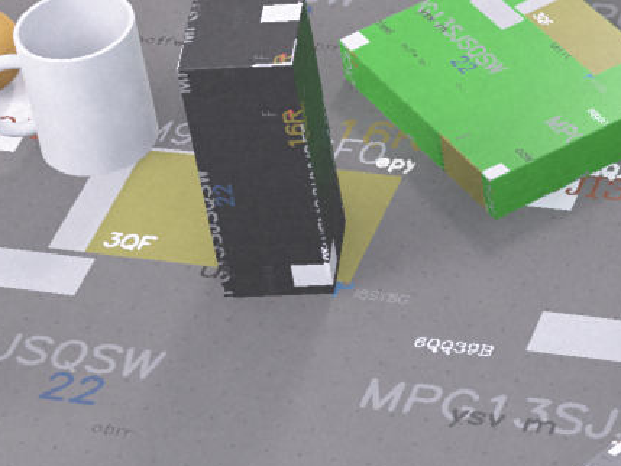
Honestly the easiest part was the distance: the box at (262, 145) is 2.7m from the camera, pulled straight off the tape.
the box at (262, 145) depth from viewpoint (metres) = 2.7
